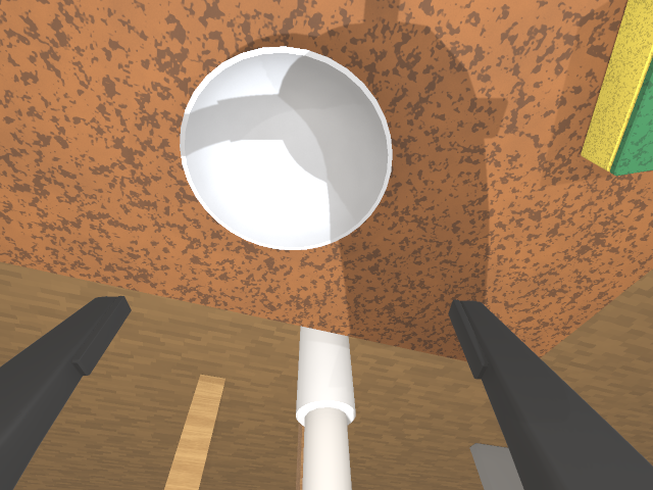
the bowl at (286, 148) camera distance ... 0.252 m
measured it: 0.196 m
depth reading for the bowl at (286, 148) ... 0.196 m
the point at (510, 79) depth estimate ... 0.179 m
